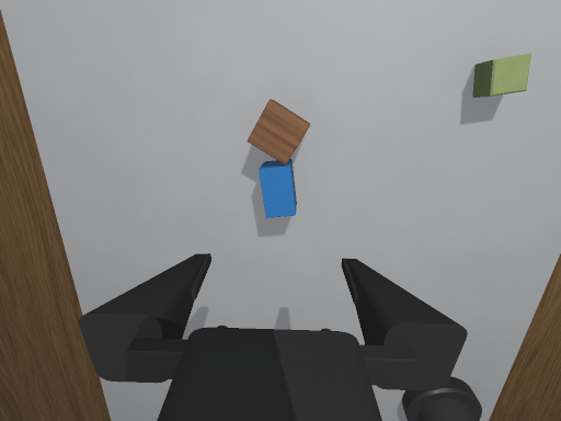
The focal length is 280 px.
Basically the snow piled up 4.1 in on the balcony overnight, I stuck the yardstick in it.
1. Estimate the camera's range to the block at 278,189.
Somewhere near 9.6 in.
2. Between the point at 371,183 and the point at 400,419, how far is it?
Around 13.4 in, point to point.
